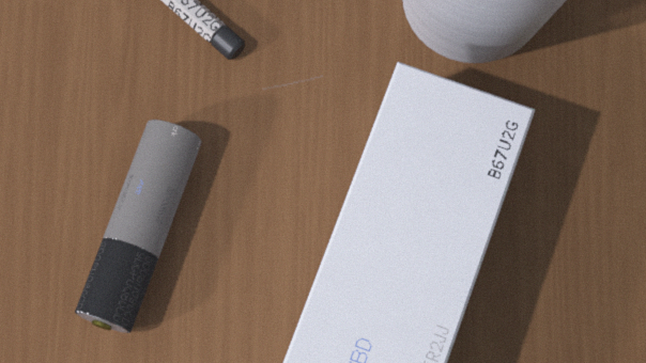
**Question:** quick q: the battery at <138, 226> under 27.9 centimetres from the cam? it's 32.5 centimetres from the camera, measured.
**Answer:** Nope

